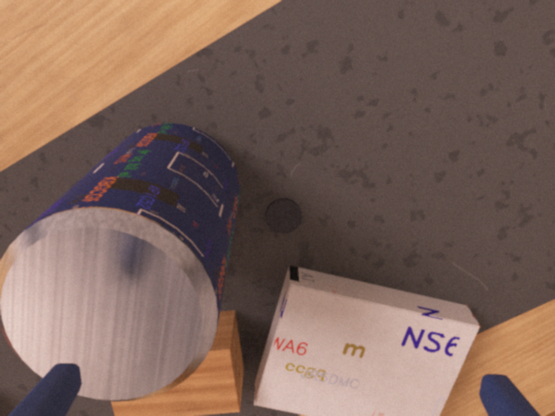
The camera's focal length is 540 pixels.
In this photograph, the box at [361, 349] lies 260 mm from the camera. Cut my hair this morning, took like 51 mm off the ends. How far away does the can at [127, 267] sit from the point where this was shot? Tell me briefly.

It's 140 mm away.

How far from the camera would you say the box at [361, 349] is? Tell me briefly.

The answer is 260 mm.

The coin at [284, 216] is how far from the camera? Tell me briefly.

That's 255 mm.

